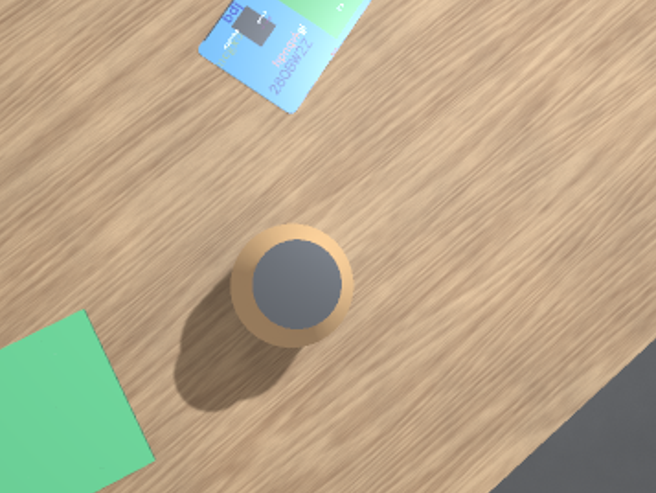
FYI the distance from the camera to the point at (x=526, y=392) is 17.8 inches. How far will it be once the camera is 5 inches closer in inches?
12.8 inches
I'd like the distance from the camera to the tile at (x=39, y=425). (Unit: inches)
roughly 16.7 inches
